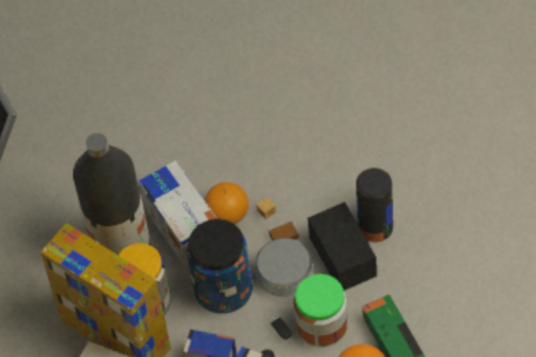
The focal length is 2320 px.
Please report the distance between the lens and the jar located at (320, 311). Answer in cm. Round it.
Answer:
331
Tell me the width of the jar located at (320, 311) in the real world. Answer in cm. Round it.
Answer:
8
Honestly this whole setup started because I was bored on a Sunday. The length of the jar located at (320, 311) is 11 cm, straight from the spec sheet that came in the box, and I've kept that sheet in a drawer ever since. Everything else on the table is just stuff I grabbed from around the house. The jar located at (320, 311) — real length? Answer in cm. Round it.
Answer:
11
